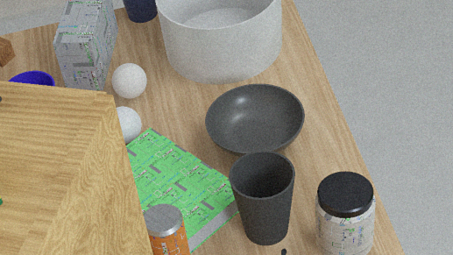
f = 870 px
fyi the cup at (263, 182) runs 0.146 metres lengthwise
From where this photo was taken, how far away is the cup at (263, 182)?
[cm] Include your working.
Actual size ≈ 14.6 cm (your figure)
Edge pixels: (261, 151), (261, 244)
Apparent size = 244 − 151 = 93 px
Depth = focal length × actual size ÷ apparent size = 870 × 14.6 ÷ 93 = 136.6 cm
